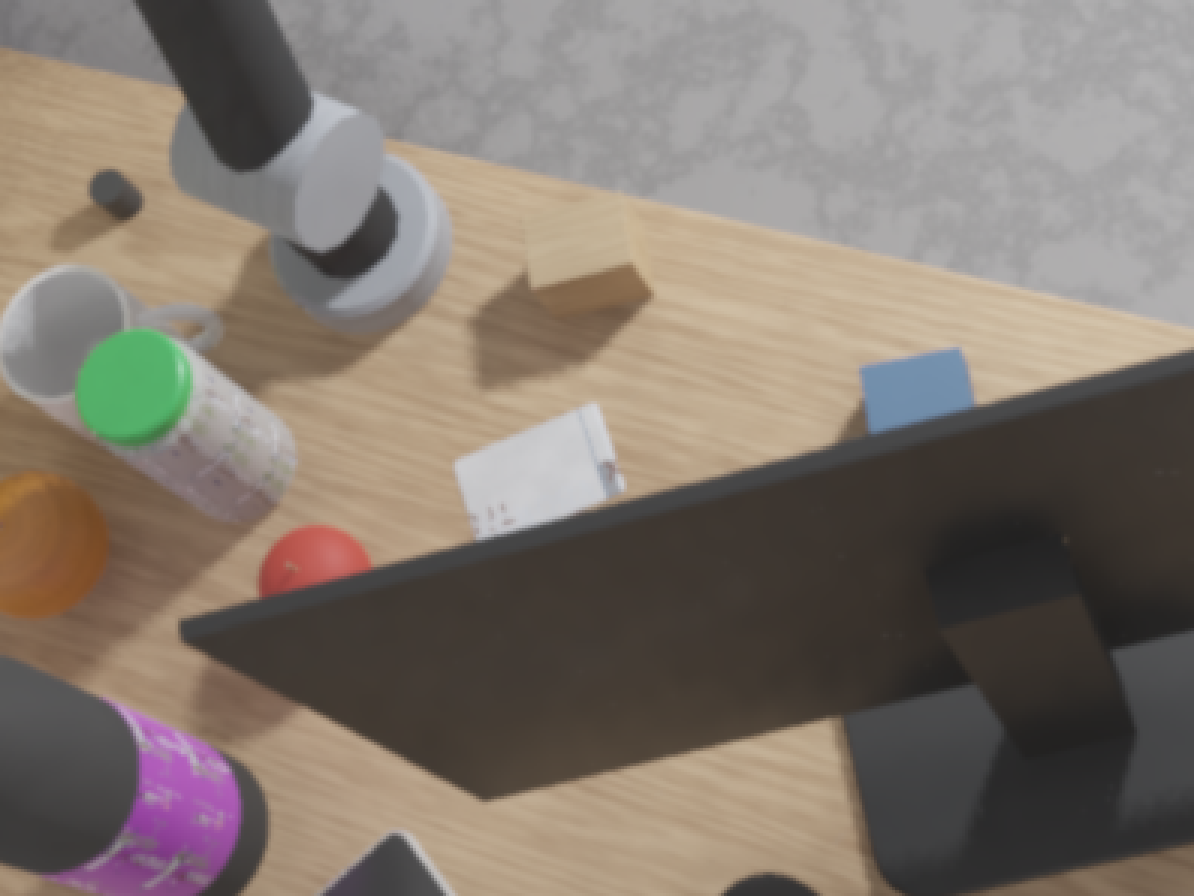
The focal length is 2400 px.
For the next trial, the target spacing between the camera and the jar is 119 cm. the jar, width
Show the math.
Depth ≈ 124.7 cm
Opposite edges: (154, 475), (220, 374)
Size in the image = √((220 − 154)² + (475 − 374)²) = 121 px
Actual size = depth × size in the image / focal length = 124.7 × 121 / 2400 = 6.3 cm
